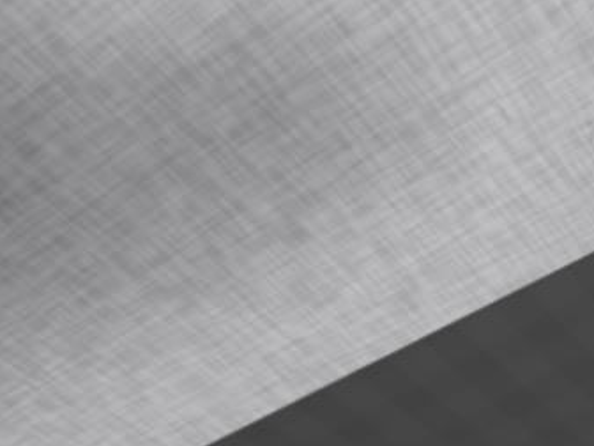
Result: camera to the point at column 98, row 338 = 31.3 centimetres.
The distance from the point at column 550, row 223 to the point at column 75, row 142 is 13.9 centimetres.
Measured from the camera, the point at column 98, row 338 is 31.3 centimetres away.
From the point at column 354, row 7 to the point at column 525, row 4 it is 4.2 centimetres.
